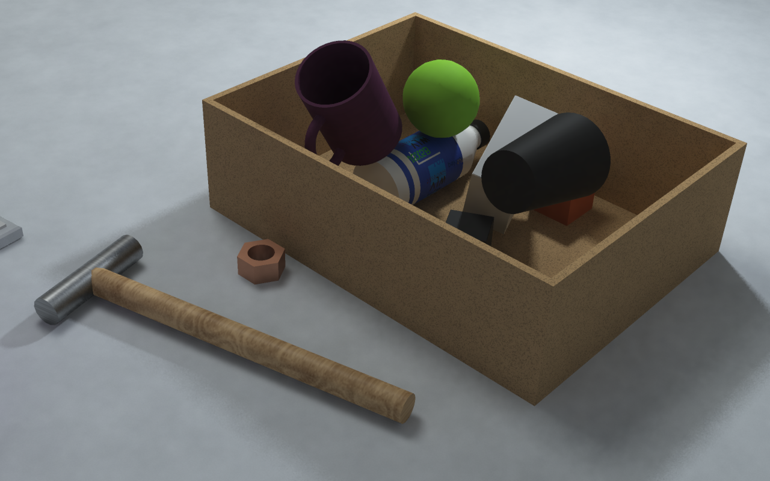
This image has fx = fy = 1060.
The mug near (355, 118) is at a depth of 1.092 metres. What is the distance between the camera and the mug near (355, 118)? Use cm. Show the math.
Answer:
Depth ≈ 109.2 cm (given)
So the depth is 109.2 cm.
